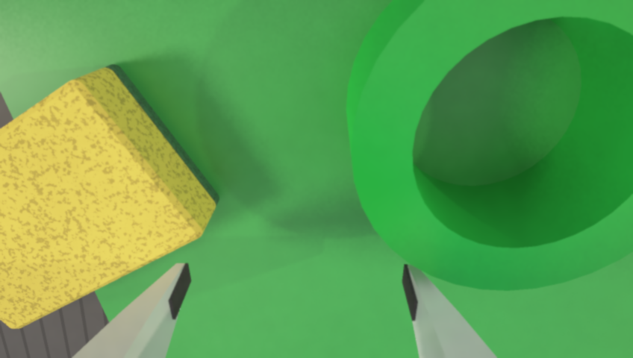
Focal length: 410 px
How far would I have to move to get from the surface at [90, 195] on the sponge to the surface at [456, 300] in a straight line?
181 mm
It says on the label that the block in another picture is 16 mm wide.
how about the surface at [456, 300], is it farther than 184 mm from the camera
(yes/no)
yes
